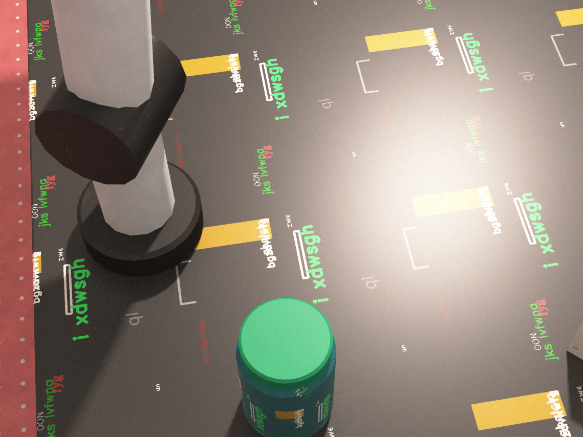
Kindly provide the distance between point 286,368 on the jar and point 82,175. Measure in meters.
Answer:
0.216 m.
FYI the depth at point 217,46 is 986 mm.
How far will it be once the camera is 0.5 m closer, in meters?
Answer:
0.486 m.
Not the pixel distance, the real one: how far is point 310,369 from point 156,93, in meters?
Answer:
0.23 m.
